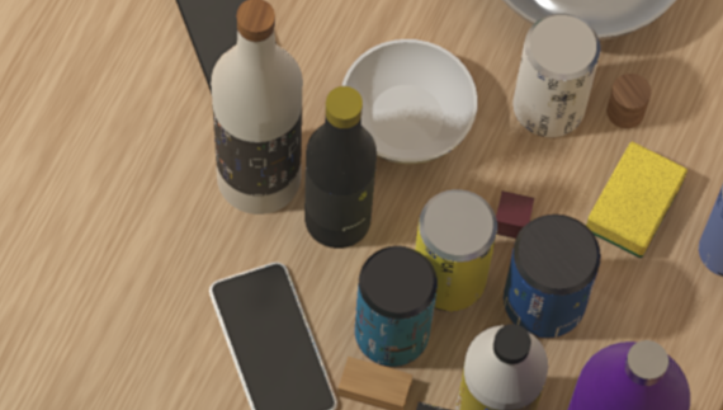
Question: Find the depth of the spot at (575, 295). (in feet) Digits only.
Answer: 6.6

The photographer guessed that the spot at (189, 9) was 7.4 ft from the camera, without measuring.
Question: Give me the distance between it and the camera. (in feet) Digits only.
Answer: 7.2

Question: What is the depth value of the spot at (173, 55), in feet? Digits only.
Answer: 7.2

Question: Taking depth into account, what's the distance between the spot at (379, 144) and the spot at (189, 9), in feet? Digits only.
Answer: 0.7

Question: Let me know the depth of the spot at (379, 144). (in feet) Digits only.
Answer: 7.1

